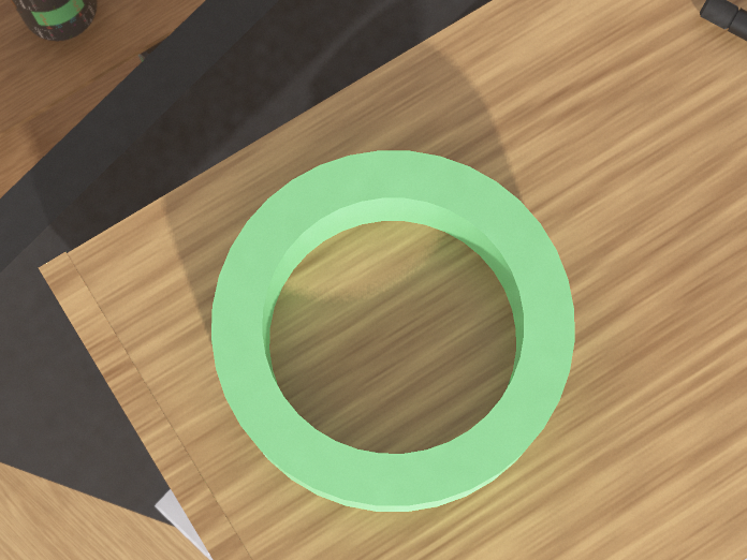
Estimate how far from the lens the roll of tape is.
About 396 millimeters.
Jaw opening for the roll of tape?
About 105 millimeters.
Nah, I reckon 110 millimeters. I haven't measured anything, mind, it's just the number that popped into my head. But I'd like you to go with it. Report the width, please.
About 105 millimeters.
